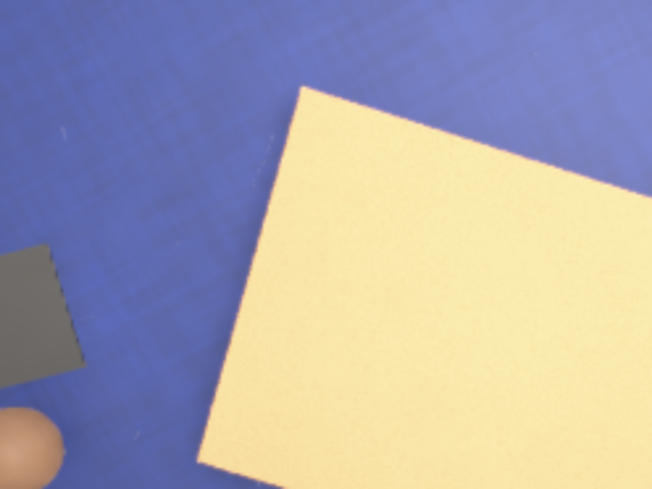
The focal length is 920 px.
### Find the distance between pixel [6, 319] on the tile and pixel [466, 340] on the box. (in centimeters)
22.5 cm

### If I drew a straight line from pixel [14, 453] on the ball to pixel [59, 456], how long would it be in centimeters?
2.3 cm

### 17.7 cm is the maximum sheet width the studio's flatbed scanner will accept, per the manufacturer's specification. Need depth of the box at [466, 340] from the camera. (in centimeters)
41 cm

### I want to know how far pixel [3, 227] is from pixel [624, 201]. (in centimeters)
29.3 cm

